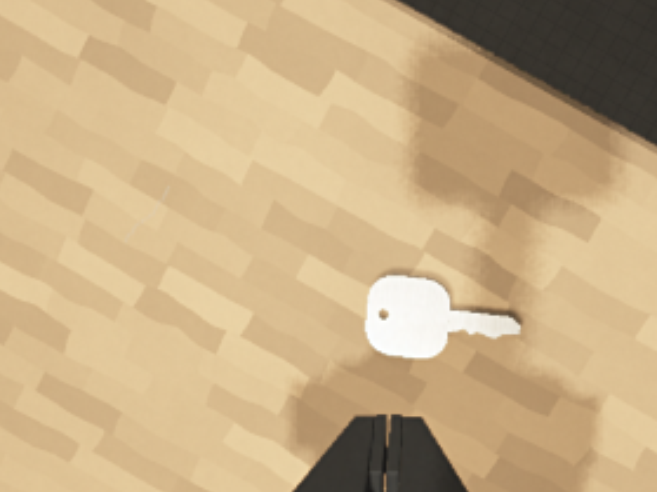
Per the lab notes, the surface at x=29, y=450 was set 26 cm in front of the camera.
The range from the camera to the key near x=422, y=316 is 21.5 cm.
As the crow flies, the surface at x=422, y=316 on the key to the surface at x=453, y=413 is 3.1 cm.
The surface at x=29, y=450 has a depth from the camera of 26 cm.
